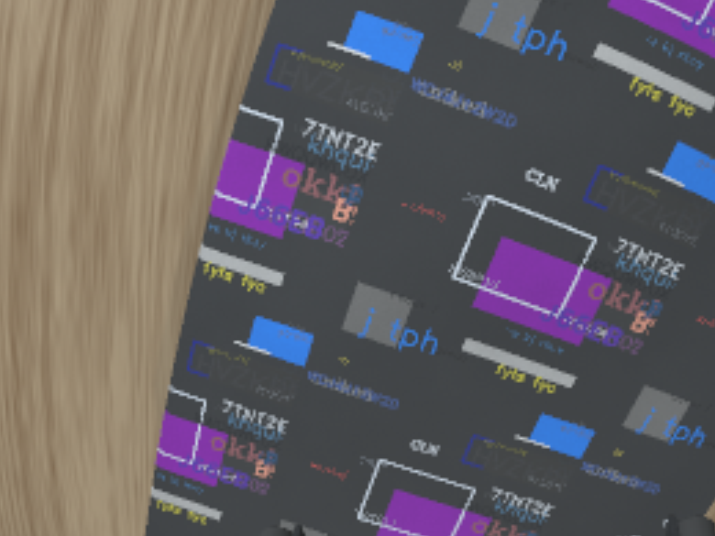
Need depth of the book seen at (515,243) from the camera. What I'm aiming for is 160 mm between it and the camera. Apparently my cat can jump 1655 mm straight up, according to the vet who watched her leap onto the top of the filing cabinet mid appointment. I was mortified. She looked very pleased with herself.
184 mm
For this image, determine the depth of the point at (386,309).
195 mm
